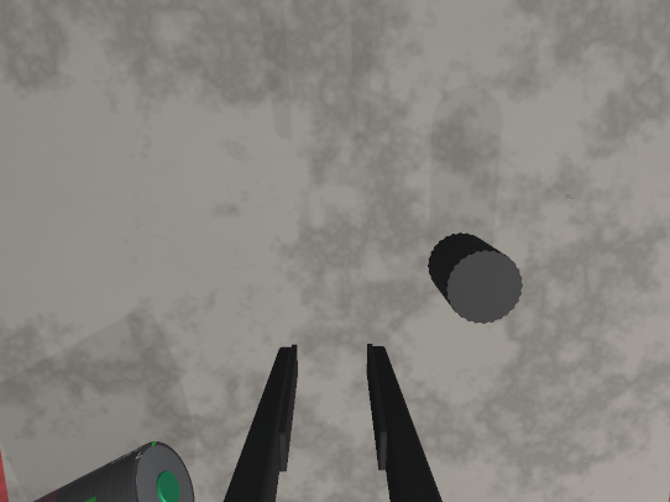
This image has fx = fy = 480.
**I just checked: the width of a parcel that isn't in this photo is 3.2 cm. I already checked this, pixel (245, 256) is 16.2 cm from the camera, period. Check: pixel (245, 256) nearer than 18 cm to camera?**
yes

